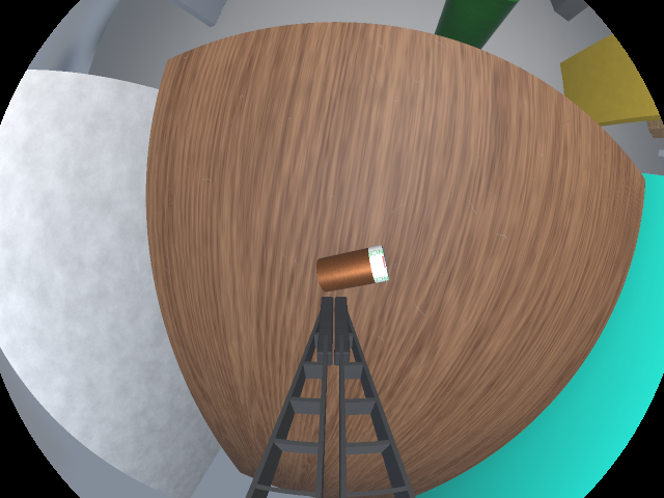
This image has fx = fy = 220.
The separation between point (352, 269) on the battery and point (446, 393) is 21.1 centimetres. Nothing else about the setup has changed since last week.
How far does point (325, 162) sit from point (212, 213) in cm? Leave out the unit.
12.2

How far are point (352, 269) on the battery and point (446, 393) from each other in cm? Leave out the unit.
21.1

